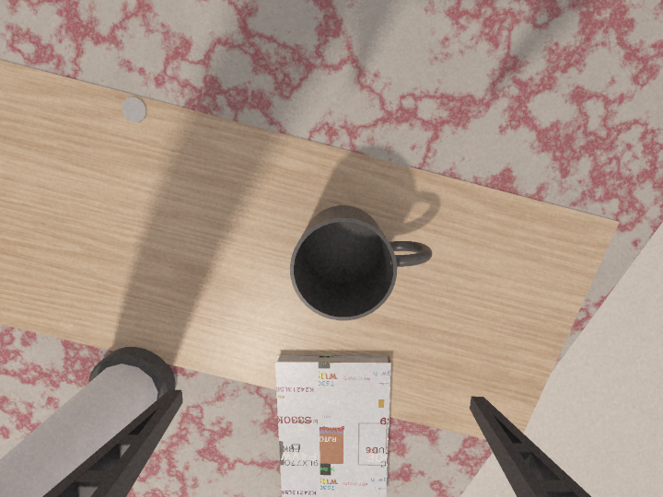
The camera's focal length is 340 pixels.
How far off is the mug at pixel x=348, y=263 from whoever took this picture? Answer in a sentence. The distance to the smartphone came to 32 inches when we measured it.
The depth is 14 inches.
